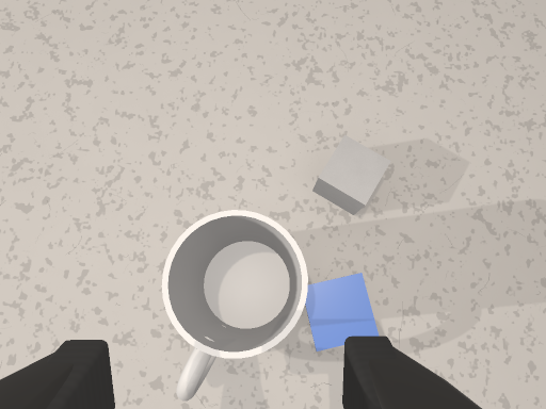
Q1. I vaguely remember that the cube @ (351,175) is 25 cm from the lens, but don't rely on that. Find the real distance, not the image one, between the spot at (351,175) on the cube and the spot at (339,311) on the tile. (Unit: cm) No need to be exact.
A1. 10

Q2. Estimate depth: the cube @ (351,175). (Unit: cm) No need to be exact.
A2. 28

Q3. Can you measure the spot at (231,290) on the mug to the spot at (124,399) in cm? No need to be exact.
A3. 11

